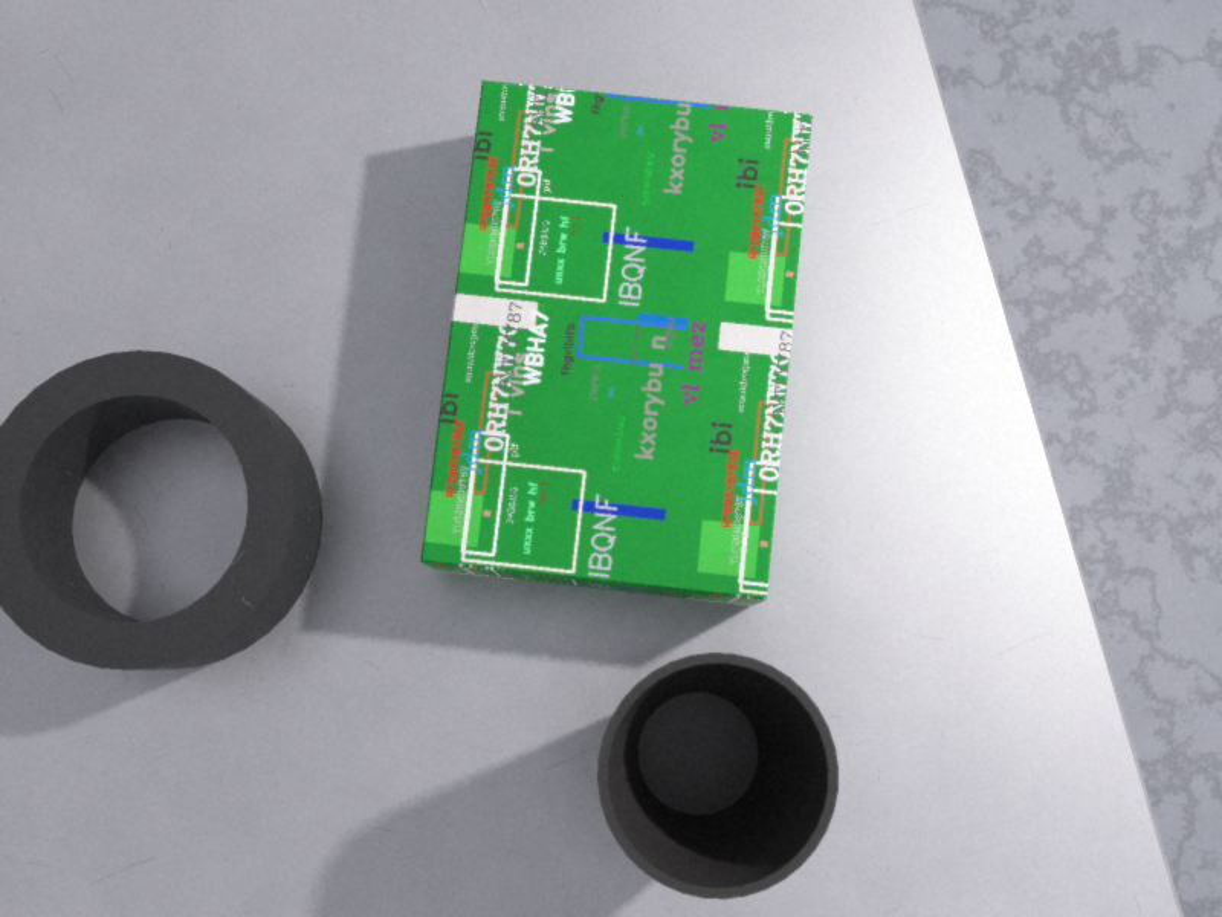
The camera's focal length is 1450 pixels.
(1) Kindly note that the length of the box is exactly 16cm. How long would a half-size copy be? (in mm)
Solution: 80 millimetres
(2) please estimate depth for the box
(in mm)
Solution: about 461 millimetres
